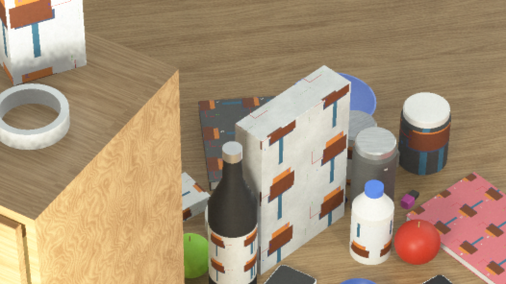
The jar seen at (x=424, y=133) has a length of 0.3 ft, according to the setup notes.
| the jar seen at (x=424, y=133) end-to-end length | 0.3 ft |
